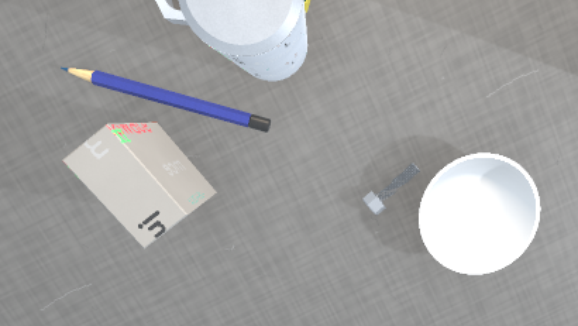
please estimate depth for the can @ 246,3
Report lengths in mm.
183 mm
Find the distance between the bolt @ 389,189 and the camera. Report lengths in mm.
309 mm
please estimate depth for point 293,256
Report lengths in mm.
332 mm
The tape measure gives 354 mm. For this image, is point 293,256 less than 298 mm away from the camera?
no
